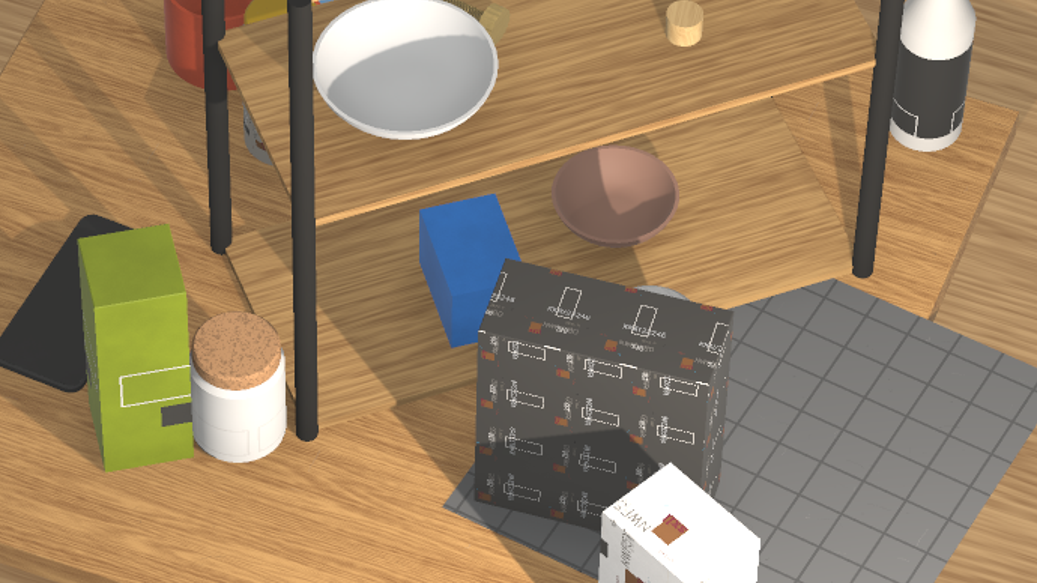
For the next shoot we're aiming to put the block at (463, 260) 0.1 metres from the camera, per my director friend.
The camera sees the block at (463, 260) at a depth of 4 metres.
